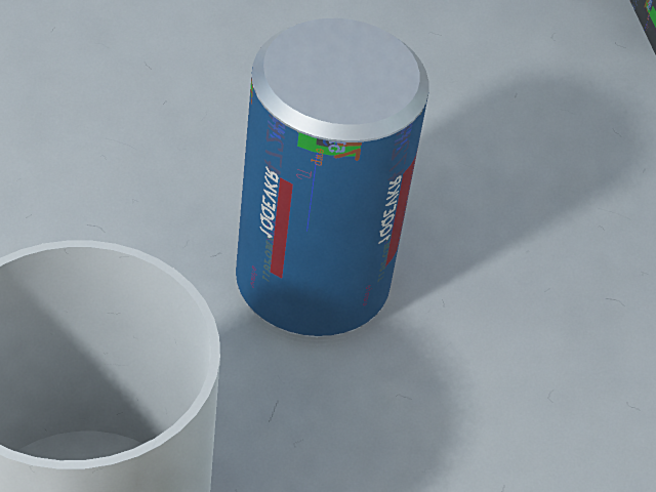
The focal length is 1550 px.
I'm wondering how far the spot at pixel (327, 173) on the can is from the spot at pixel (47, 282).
about 11 cm
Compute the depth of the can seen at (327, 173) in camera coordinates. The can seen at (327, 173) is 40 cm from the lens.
40 cm
